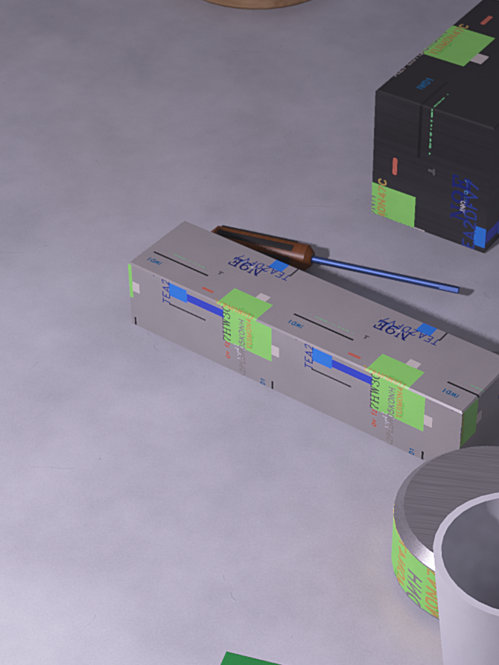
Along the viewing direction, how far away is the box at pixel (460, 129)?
36.4 in
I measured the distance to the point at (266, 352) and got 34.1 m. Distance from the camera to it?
That 34.1 m doesn't fit this picture. I'd estimate 34.1 in.
